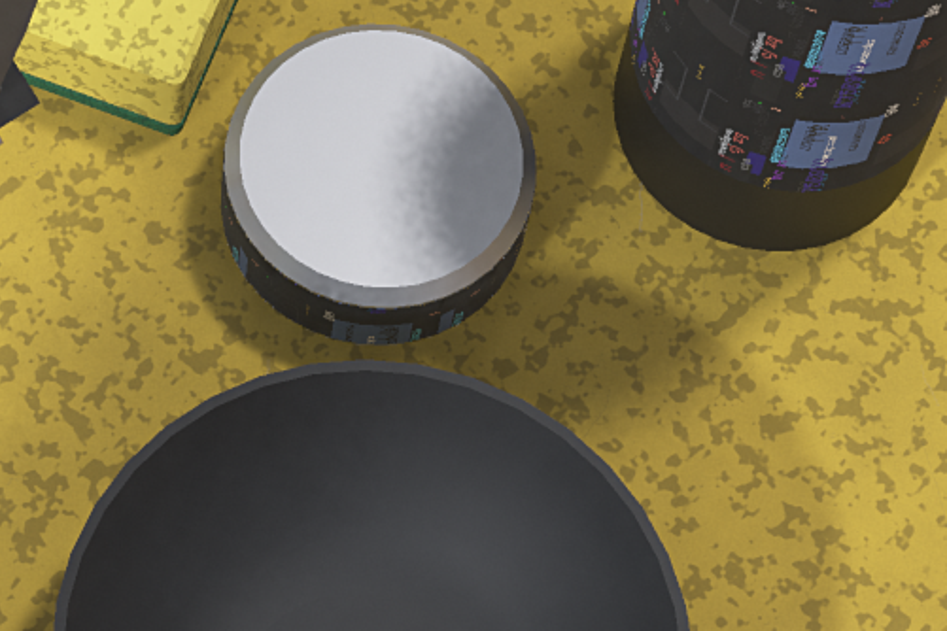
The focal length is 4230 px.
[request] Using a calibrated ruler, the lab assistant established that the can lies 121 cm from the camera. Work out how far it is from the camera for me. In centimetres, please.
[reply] 121 cm
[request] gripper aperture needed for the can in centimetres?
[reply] 8.9 cm
